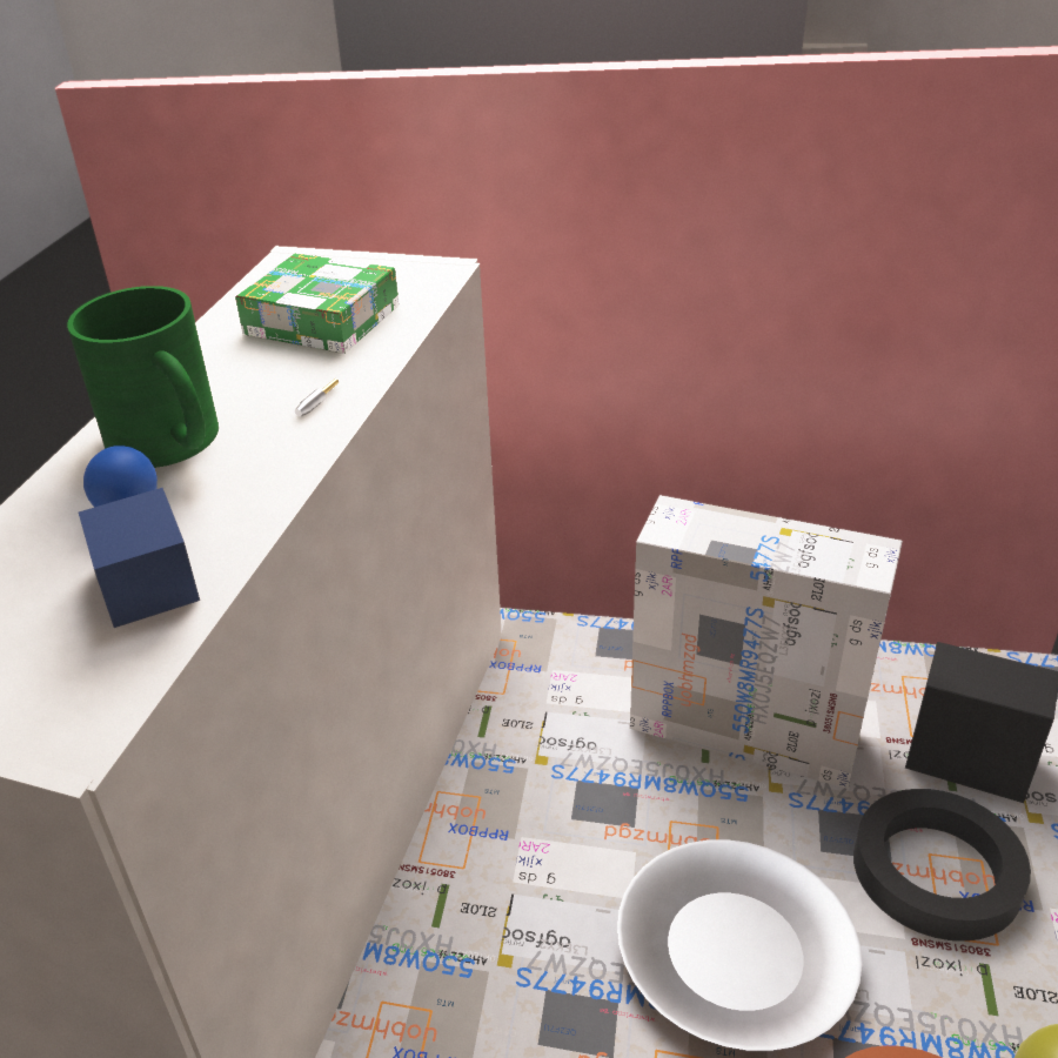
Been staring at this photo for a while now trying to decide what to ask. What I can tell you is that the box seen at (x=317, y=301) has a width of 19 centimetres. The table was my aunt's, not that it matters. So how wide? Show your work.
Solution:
Actual span = 19.0 cm (your figure)
No estimate is needed, so the answer is 19.0 cm.
